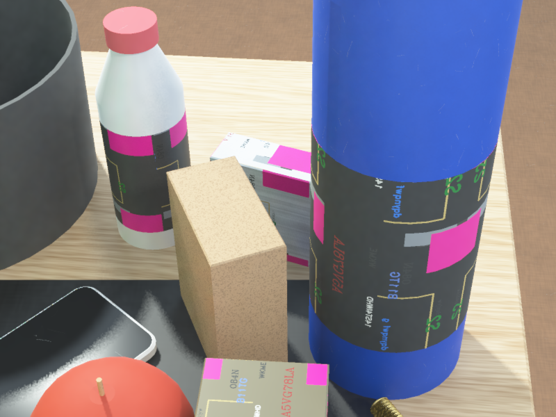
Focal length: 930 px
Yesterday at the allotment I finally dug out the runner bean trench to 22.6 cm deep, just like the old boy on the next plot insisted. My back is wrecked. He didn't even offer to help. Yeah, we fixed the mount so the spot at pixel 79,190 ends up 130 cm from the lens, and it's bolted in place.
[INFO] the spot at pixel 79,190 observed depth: 130 cm
